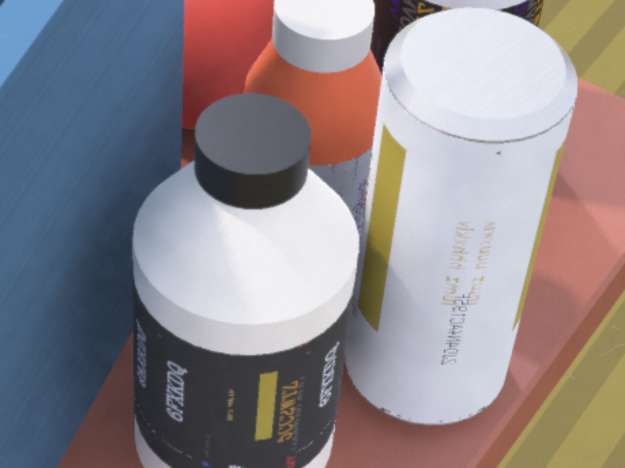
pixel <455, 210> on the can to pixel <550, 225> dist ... 149 mm
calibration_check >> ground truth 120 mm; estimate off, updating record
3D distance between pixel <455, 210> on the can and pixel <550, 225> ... 120 mm
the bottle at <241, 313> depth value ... 361 mm
